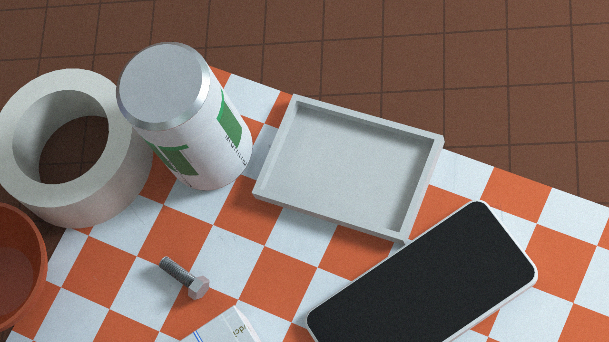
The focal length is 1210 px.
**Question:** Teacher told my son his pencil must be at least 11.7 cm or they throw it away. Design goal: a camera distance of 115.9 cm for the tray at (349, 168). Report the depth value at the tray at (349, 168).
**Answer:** 88.5 cm

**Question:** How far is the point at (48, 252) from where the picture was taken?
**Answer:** 91.7 cm

